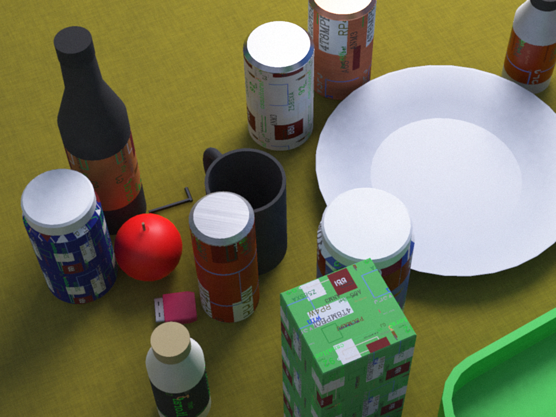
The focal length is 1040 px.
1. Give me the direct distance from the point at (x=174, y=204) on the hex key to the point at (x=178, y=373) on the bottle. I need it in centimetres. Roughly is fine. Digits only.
24
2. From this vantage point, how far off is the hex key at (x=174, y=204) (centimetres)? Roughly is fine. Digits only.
100
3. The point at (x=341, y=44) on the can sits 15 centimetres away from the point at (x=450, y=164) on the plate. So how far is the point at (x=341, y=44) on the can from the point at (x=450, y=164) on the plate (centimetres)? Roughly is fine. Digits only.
15
